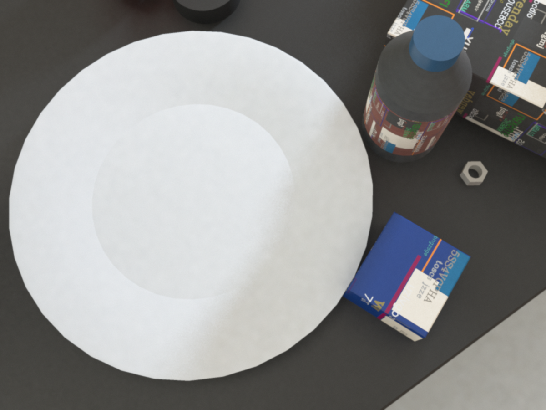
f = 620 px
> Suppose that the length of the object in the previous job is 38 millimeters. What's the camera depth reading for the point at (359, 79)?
492 millimeters
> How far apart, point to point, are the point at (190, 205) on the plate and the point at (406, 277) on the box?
166 millimeters
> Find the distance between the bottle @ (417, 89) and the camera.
378 millimeters
